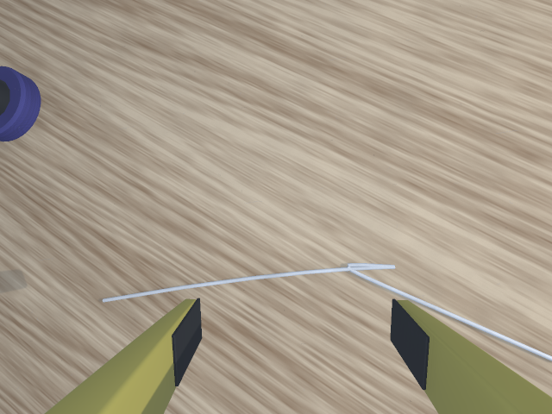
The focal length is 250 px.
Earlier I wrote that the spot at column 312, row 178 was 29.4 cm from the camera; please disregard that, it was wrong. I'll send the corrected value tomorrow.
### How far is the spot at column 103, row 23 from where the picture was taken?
~31.7 cm

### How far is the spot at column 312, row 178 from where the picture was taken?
~25.8 cm

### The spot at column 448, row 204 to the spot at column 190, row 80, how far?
~30.3 cm

